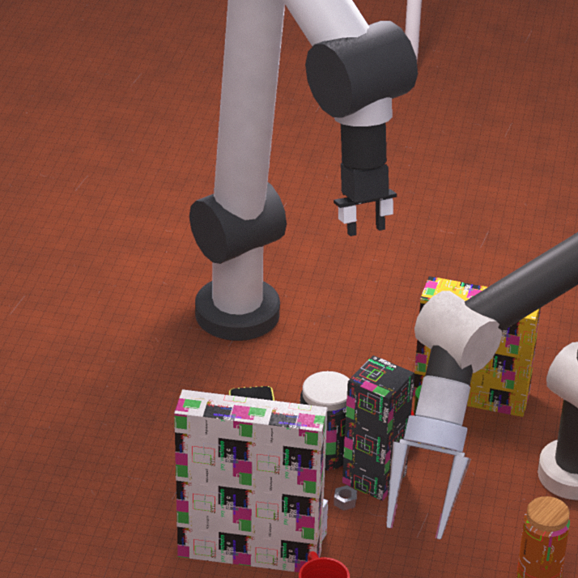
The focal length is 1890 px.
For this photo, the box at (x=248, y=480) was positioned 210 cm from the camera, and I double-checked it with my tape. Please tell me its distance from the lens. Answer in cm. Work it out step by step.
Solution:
Depth ≈ 210.0 cm (your figure)
No estimate is needed, so the answer is 210.0 cm.
